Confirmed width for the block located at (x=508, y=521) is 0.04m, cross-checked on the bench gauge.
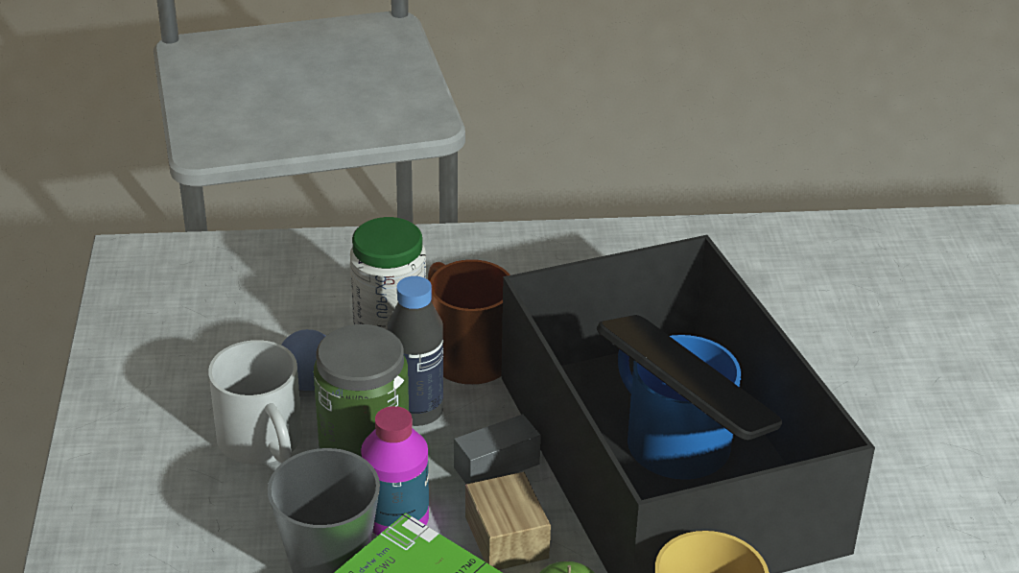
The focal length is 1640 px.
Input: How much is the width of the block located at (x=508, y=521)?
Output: 0.04m
